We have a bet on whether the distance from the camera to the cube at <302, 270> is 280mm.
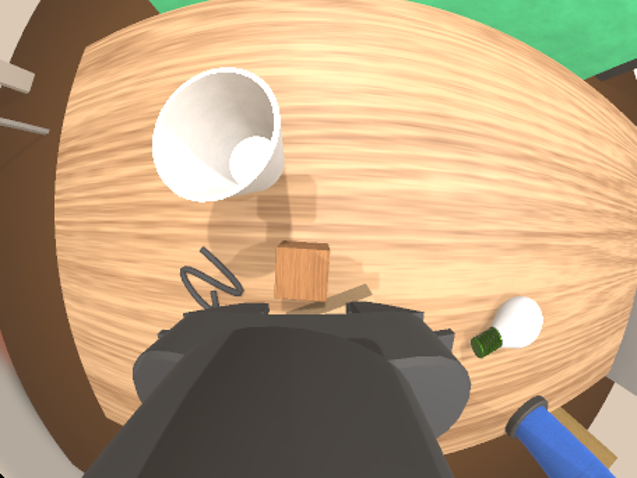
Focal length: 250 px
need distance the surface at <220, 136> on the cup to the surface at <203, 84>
From the surface at <220, 136> on the cup to the surface at <203, 84> it is 62mm.

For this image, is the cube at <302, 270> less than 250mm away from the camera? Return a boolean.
true

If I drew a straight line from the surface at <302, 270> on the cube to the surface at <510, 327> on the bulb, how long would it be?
A straight line from the surface at <302, 270> on the cube to the surface at <510, 327> on the bulb would be 211mm long.

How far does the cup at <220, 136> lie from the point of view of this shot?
Measured from the camera, the cup at <220, 136> is 176mm away.

